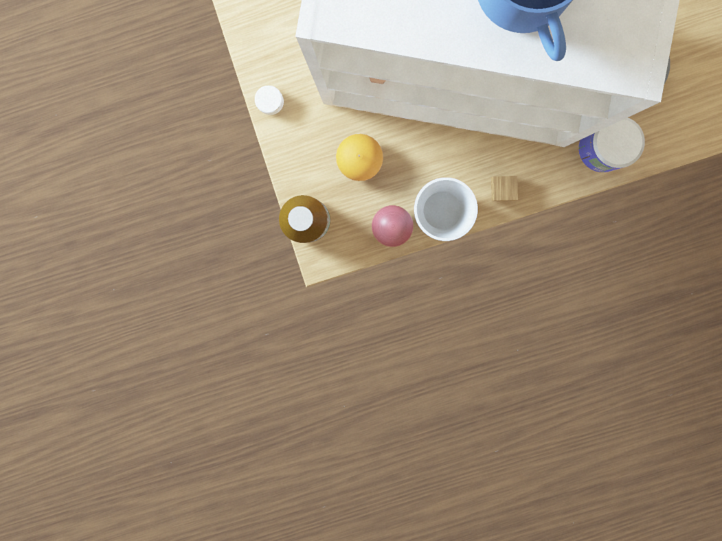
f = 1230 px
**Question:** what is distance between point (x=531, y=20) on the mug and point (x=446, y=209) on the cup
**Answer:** 654 mm

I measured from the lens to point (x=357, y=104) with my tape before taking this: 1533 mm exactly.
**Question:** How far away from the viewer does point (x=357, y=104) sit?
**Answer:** 1533 mm

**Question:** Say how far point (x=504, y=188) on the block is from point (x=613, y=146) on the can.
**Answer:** 151 mm

